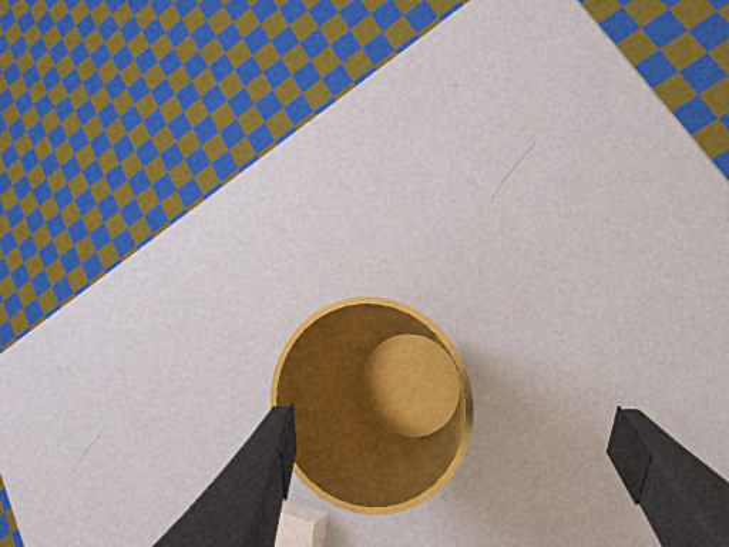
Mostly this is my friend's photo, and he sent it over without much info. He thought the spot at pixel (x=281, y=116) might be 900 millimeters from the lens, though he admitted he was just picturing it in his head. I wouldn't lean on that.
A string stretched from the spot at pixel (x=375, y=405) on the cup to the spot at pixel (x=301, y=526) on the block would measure 78 millimeters.
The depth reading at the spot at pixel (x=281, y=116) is 1107 millimeters.
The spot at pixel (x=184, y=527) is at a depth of 81 millimeters.
